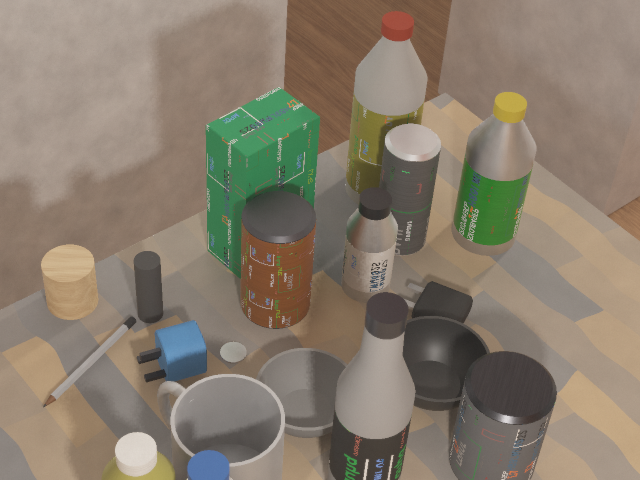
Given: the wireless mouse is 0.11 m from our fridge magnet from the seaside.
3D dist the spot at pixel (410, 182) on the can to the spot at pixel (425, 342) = 0.15 m
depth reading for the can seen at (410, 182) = 1.15 m
